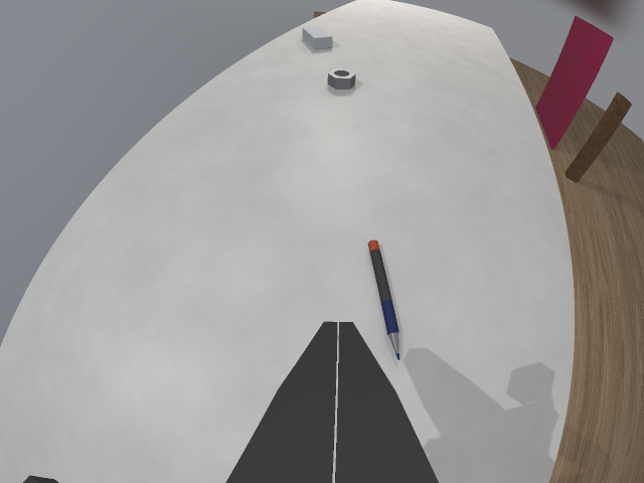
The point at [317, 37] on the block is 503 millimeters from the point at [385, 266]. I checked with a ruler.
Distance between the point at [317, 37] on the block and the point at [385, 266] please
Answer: The stated value is 503 millimeters.
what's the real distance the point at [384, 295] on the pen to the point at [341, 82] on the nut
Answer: 333 millimeters
